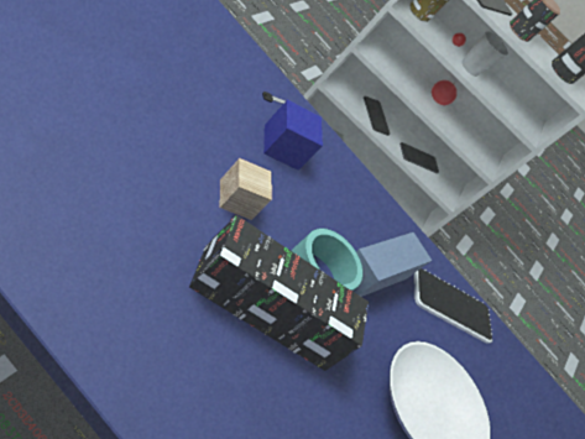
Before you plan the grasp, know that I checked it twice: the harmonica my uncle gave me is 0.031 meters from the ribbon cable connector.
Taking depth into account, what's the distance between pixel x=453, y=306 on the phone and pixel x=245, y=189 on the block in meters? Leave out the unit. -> 0.403
